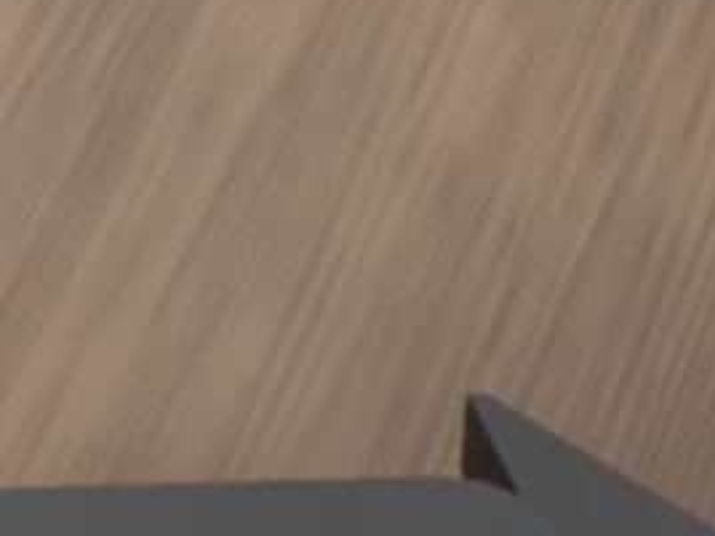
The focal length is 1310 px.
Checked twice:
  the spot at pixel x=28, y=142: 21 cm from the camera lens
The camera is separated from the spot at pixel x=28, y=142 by 21 cm.
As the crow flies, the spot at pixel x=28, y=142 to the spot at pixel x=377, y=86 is 7.1 cm.
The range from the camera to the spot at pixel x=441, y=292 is 25.5 cm.
